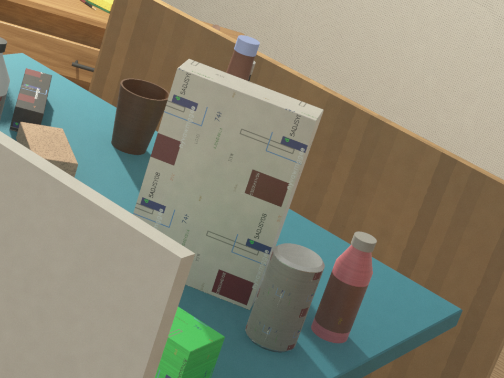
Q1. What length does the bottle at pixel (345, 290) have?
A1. 0.15 meters

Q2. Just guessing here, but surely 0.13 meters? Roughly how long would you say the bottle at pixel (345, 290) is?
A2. 0.15 meters

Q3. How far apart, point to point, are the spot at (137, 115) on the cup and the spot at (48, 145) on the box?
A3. 0.17 meters

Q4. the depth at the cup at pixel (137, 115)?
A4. 2.01 meters

